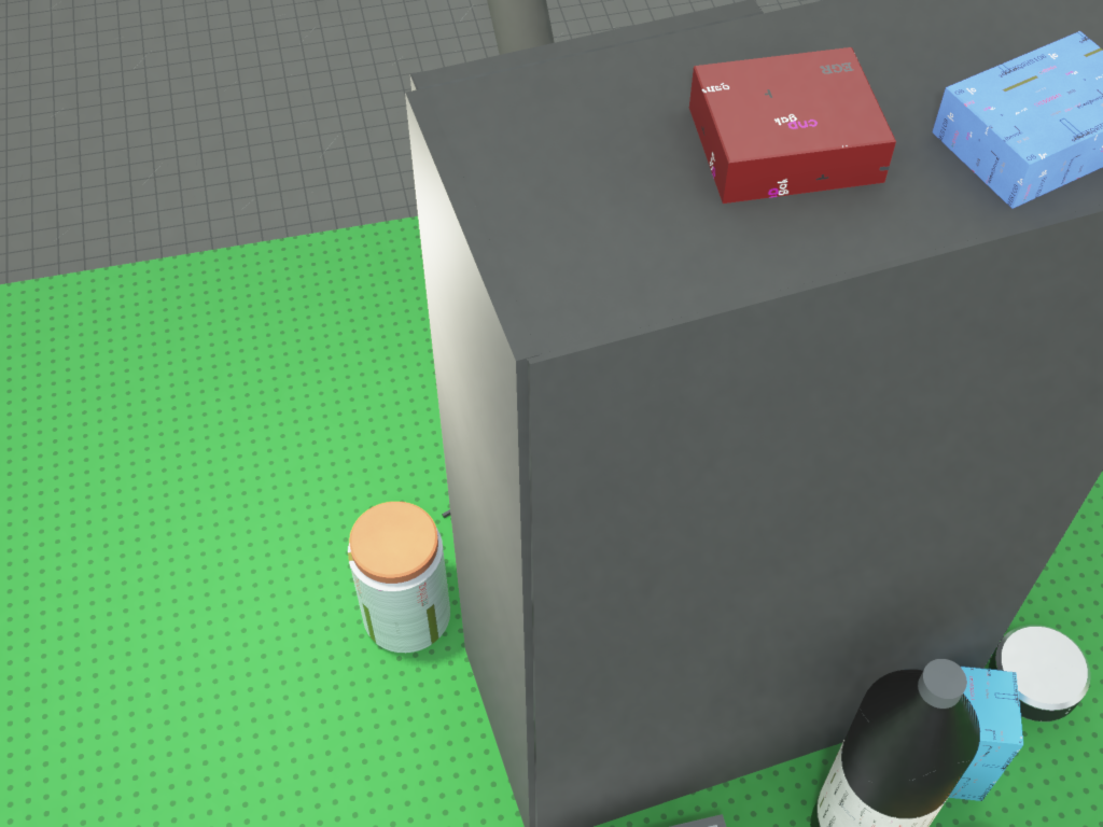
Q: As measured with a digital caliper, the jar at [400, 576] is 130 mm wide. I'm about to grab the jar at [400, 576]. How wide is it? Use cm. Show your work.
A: Real span ≈ 13.0 cm (from the question)
Answer: 13.0 cm
